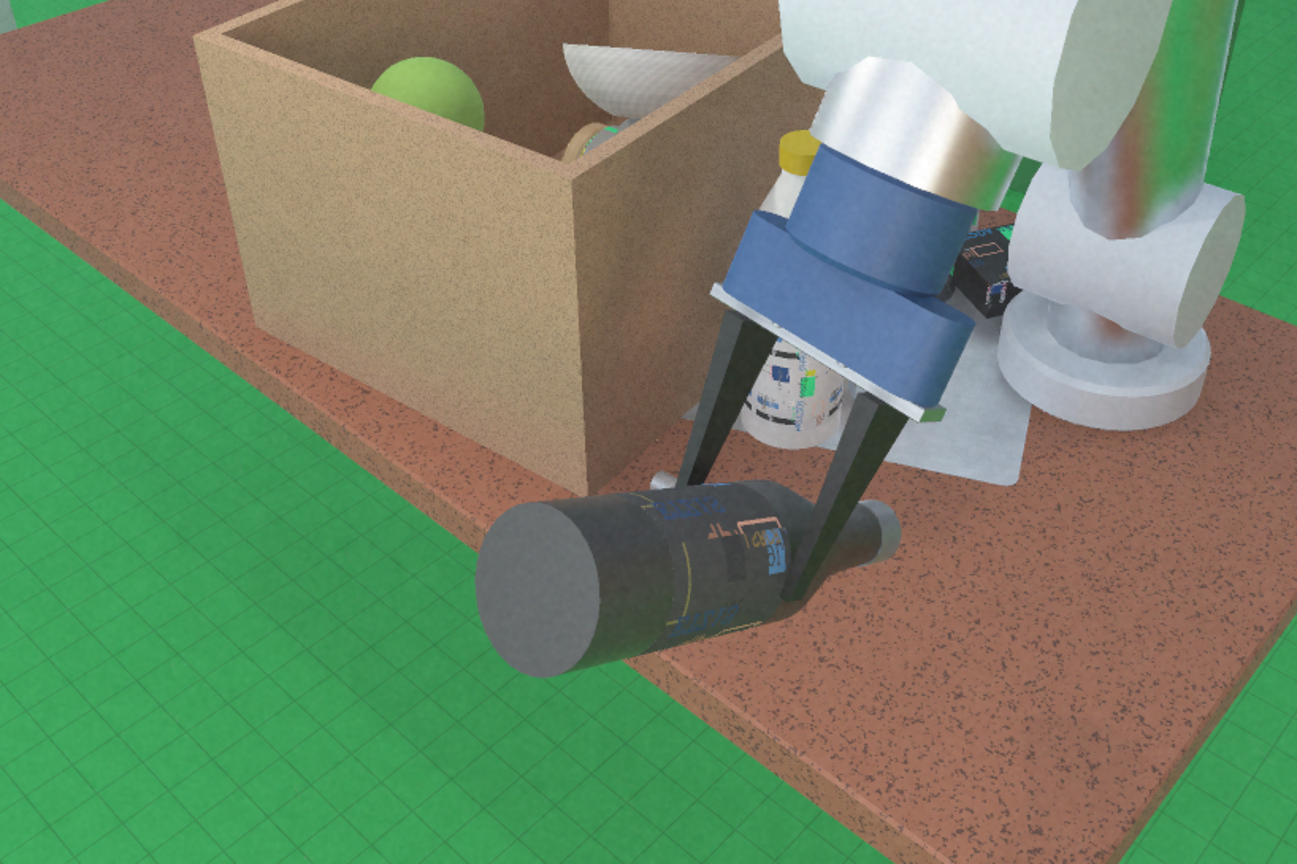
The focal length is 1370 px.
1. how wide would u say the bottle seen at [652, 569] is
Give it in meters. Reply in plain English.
In reality, the bottle seen at [652, 569] is 0.057 meters wide.
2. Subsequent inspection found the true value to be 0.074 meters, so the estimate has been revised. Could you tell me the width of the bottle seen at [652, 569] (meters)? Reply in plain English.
In reality, the bottle seen at [652, 569] is 0.074 meters wide.
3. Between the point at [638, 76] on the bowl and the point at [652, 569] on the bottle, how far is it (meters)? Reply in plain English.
Going straight from the point at [652, 569] on the bottle to the point at [638, 76] on the bowl covers 0.603 meters.
